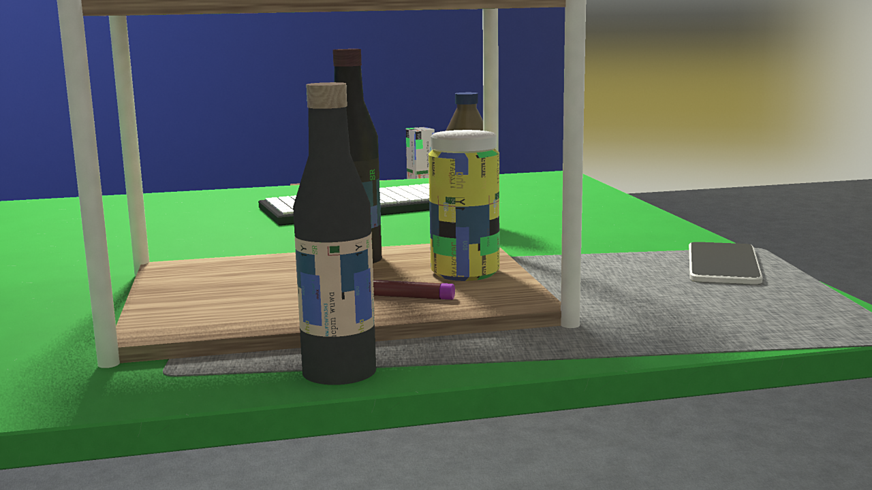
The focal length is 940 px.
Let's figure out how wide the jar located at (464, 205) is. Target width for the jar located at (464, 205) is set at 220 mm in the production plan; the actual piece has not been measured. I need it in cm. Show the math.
Depth ≈ 95.4 cm
Opposite edges: (429, 205), (499, 205)
Span in pixels = 499 - 429 = 70 px
Real span = depth · span in pixels / focal length = 95.4 · 70 / 940 = 7.1 cm
